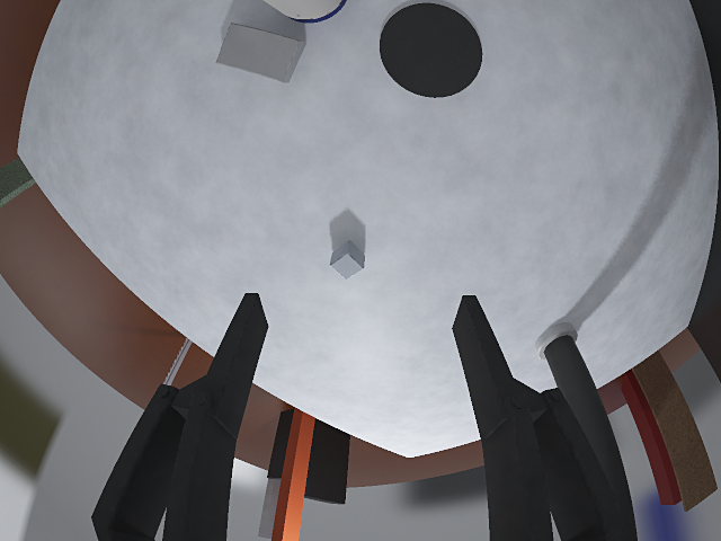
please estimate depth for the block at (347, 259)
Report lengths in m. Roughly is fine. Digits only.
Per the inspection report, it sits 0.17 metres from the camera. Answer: 0.17
